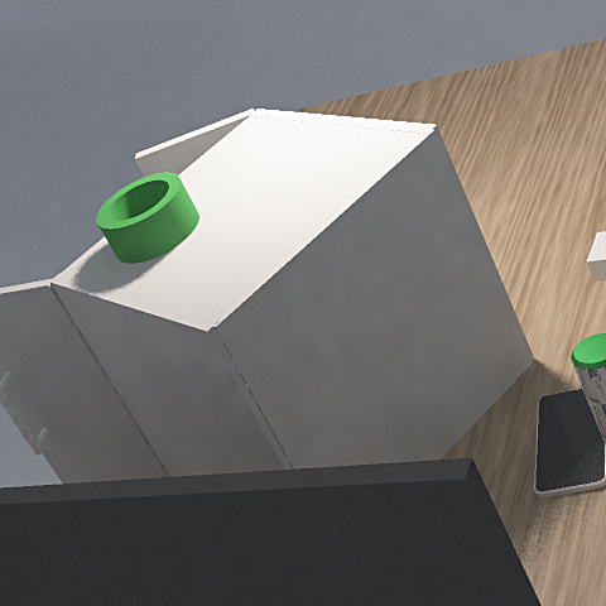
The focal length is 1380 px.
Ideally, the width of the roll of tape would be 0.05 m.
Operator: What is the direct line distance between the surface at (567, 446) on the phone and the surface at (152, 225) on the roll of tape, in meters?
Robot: 0.5 m.
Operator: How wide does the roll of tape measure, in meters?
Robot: 0.1 m.
